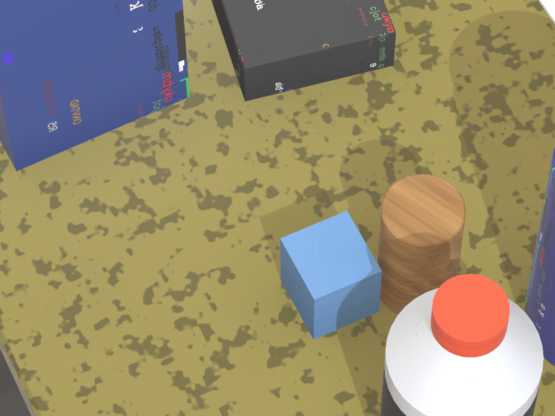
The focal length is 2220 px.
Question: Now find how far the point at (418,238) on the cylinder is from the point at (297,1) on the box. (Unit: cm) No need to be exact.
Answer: ~17 centimetres

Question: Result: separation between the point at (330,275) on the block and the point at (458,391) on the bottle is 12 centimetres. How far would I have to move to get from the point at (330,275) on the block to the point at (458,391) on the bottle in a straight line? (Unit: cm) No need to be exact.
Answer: I'll go with the given 12 centimetres.

